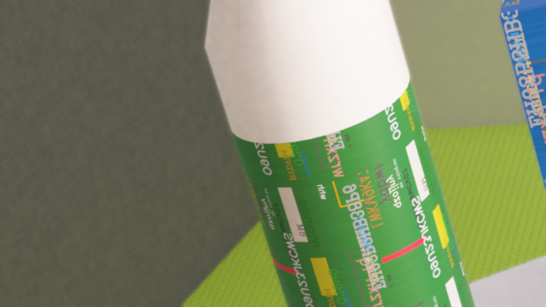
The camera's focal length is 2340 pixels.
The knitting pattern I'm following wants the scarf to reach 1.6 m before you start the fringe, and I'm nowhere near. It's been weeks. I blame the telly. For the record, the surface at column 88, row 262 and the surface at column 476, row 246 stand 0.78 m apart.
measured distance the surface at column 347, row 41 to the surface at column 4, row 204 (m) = 3.41
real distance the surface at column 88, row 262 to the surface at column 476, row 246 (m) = 0.78
